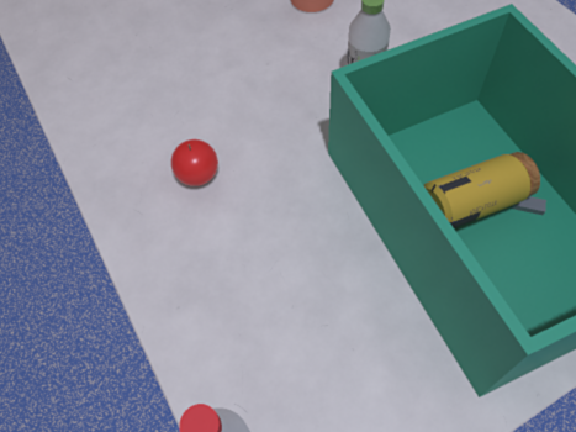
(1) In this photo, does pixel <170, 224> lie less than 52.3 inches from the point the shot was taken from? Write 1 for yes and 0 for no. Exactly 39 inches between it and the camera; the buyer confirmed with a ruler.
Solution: 1
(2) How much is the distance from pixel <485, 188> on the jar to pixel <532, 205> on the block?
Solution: 5.2 inches
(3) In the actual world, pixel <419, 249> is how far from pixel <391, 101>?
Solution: 11.7 inches
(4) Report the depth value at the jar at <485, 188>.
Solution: 34.9 inches
